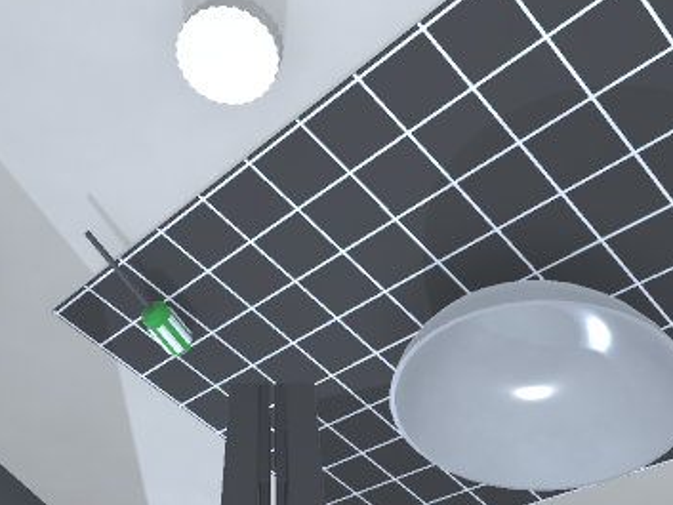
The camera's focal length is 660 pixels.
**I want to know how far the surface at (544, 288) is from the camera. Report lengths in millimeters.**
approx. 355 millimetres

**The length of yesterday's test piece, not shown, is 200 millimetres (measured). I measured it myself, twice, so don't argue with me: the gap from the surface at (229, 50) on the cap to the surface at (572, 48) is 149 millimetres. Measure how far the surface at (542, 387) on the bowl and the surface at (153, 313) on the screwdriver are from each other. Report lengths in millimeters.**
approx. 239 millimetres

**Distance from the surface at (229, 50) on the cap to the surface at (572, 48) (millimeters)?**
149 millimetres

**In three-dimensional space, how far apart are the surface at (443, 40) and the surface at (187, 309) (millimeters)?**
approx. 226 millimetres

